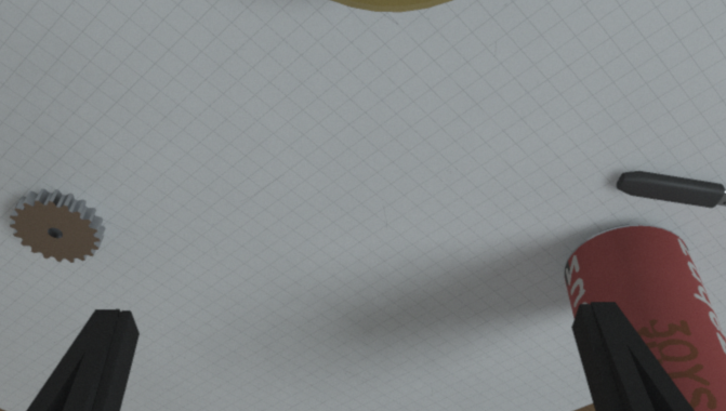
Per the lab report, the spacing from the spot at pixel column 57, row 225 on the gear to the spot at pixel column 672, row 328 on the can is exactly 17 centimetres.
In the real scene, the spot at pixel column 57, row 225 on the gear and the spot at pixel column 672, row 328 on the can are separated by 17 centimetres, point to point.
